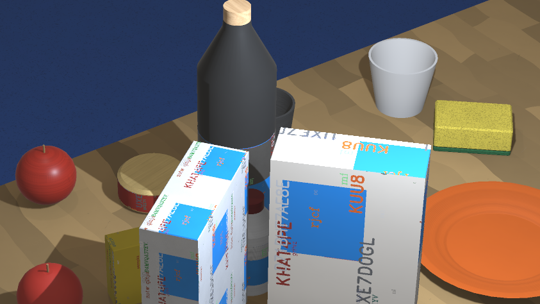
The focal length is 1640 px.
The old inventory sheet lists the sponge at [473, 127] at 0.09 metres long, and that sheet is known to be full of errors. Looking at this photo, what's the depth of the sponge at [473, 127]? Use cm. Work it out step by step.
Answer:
Actual size ≈ 9.9 cm
Opposite edges: (434, 125), (512, 130)
Size in the image = √((512 − 434)² + (130 − 125)²) = 78 px
Depth = focal length × actual size ÷ size in the image = 1640 × 9.9 ÷ 78 = 208.2 cm
